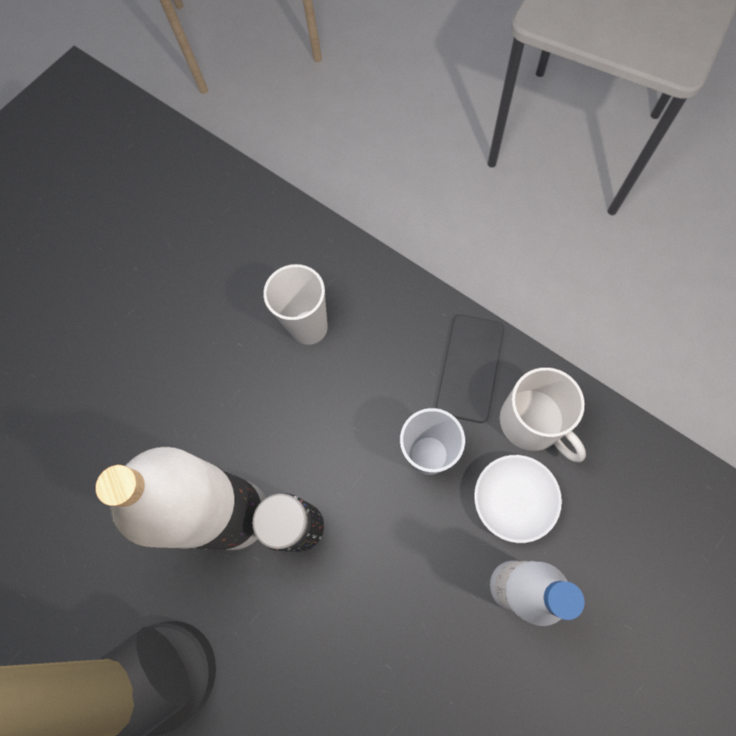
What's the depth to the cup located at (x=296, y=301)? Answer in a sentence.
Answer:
It's roughly 76.6 cm from the lens.
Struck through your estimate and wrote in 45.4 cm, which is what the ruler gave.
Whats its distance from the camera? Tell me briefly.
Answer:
Based on your figure, 45.4 cm.
